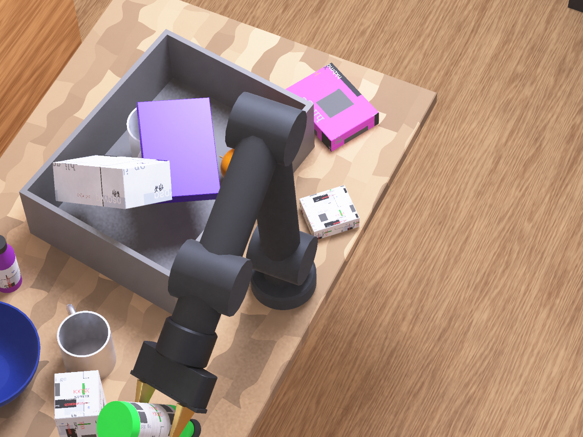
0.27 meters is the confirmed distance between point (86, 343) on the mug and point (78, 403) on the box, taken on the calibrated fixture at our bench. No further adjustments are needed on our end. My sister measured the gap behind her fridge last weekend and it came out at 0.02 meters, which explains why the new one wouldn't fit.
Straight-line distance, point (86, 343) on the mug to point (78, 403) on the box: 0.27 meters.
